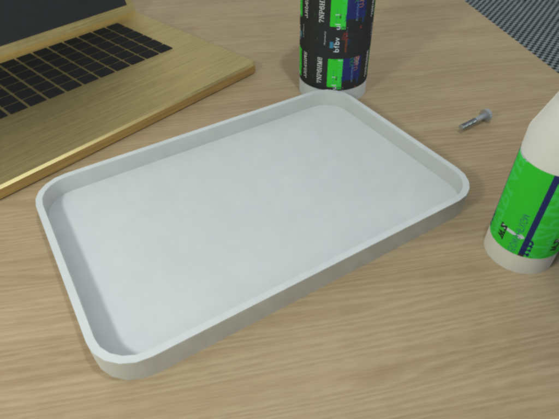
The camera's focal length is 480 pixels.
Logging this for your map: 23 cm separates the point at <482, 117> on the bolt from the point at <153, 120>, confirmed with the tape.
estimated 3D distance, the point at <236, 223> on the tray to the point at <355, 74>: 15.6 cm.
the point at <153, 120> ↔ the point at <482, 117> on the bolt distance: 23 cm.
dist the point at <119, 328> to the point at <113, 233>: 6.3 cm.
